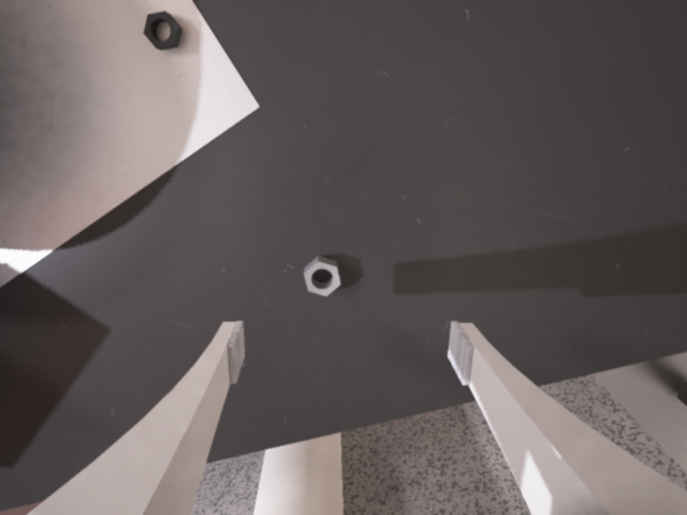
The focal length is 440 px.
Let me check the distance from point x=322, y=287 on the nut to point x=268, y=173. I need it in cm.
6 centimetres or so.
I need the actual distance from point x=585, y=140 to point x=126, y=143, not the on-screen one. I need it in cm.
Roughly 20.5 centimetres in a straight line.
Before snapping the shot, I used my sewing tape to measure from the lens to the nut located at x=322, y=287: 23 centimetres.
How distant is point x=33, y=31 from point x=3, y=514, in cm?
It comes to 205.2 centimetres.
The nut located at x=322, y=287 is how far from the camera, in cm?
From what you told me, 23 centimetres.
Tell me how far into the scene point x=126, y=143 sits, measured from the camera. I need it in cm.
The camera is 20.8 centimetres from point x=126, y=143.
